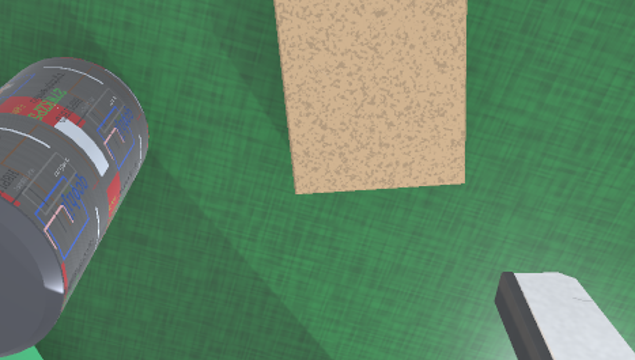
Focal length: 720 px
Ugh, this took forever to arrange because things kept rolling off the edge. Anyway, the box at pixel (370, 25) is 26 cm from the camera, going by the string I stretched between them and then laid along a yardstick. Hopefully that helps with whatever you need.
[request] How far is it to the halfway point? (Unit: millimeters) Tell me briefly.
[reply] Going by the figure you gave, it's 130 millimetres.
